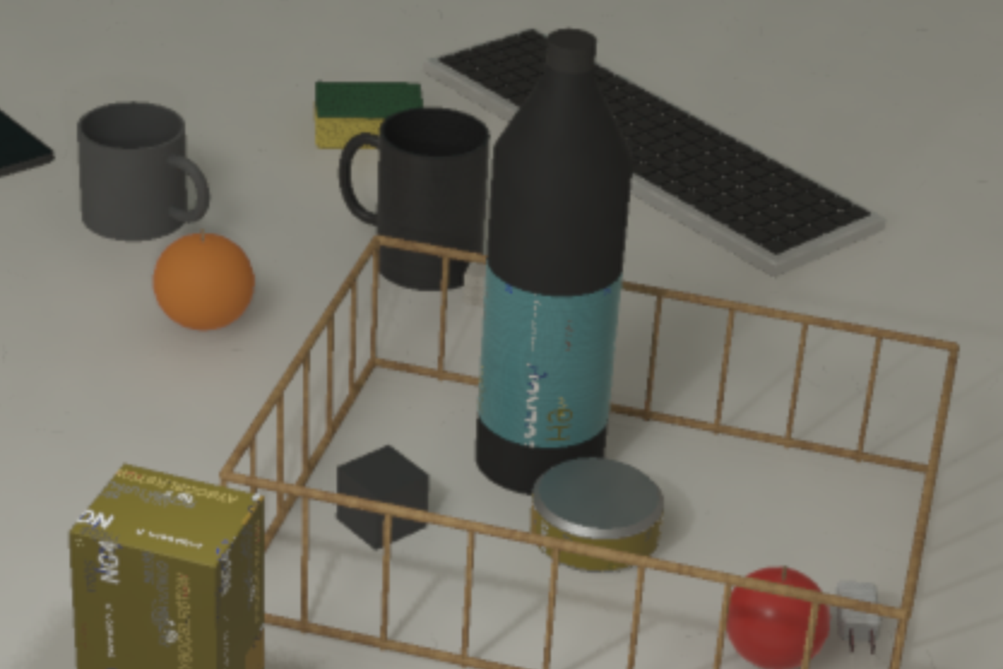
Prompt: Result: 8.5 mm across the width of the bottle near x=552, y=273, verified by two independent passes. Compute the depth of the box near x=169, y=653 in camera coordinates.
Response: Around 114.6cm

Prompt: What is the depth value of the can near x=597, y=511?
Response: Around 143.3cm

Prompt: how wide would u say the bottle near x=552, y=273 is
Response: That 8.5 mm doesn't fit this picture. I'd estimate 8.5cm.

